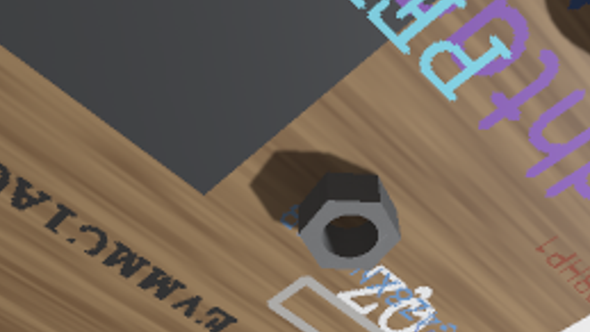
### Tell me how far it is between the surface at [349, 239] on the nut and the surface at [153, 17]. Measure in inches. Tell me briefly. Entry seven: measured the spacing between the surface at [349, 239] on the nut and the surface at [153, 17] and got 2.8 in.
It comes to 2.8 in.

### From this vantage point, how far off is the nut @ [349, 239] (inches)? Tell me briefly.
The depth is 7.8 in.

